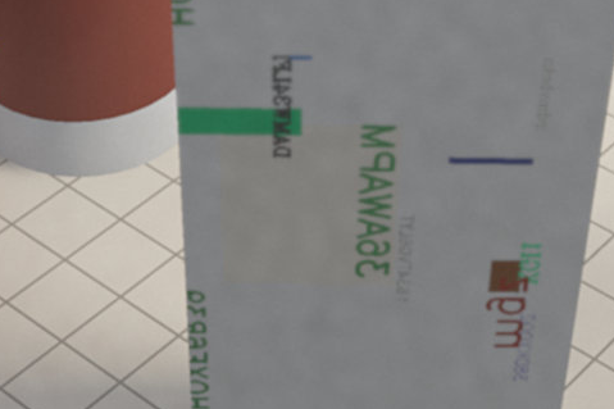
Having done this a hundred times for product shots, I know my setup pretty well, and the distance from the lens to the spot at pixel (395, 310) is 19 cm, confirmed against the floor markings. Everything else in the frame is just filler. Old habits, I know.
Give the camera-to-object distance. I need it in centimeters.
No need to estimate: it's 19 cm.

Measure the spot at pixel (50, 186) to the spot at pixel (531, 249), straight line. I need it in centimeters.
Straight line: 20 cm.

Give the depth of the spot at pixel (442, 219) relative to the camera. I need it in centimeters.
The depth is 18 cm.

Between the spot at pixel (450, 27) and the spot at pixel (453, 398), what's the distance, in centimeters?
Straight line: 5 cm.

